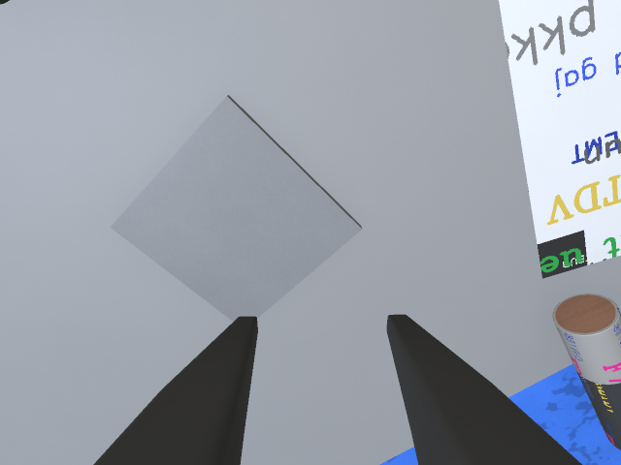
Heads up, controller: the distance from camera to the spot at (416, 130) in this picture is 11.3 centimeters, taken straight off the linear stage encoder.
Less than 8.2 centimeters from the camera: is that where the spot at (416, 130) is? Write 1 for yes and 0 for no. 0
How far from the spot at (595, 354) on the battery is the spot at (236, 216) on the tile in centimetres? about 12 centimeters
